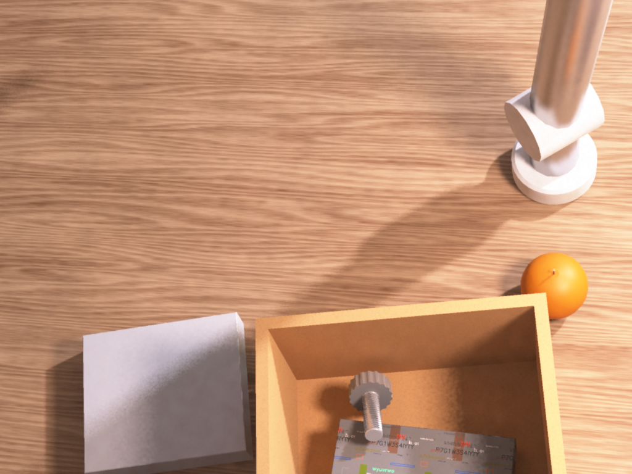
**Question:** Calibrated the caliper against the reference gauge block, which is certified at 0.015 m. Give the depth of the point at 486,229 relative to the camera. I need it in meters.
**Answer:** 1.51 m

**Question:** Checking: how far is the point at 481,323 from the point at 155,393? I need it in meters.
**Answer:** 0.39 m

